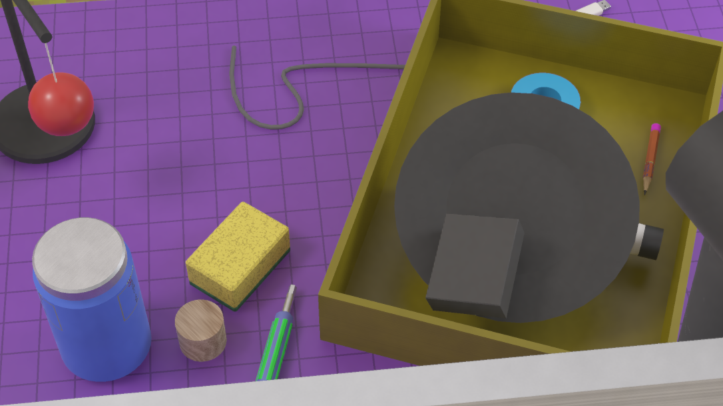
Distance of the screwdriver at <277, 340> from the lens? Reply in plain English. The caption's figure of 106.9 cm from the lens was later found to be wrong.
The camera depth at the screwdriver at <277, 340> is 113.4 cm.
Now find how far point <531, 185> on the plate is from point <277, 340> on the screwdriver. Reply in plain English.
A string stretched from point <277, 340> on the screwdriver to point <531, 185> on the plate would measure 26.7 cm.
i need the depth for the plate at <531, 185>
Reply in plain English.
The camera sees the plate at <531, 185> at a depth of 116.1 cm.
